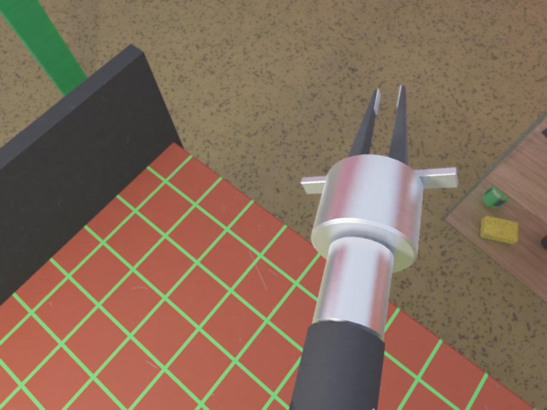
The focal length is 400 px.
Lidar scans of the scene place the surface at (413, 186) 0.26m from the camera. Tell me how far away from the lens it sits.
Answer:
0.26m.
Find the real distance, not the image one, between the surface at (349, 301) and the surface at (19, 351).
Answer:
I get 0.431m.
